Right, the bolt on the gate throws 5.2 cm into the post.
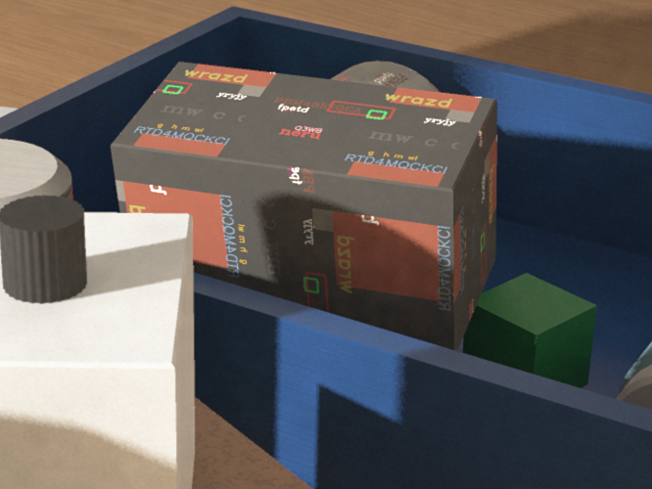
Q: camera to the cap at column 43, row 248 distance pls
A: 35.8 cm
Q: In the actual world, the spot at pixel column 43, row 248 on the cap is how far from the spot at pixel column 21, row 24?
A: 66.9 cm
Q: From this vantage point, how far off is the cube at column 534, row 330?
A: 59.2 cm
